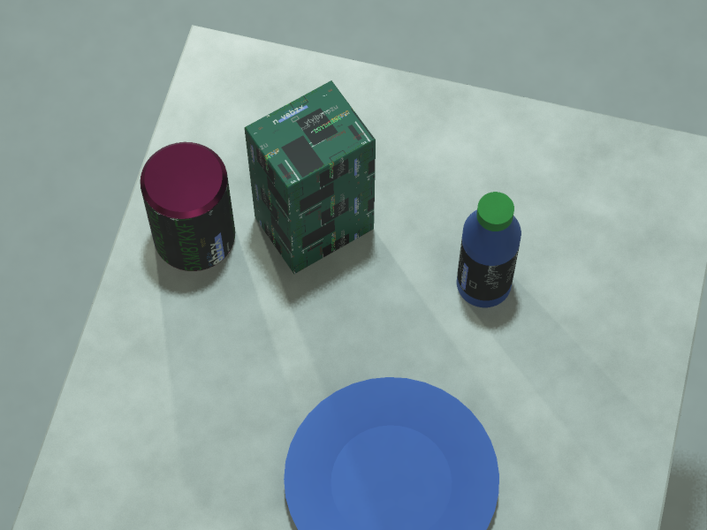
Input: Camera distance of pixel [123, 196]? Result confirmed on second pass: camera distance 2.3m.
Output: 2.3m
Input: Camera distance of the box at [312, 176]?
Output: 1.36m
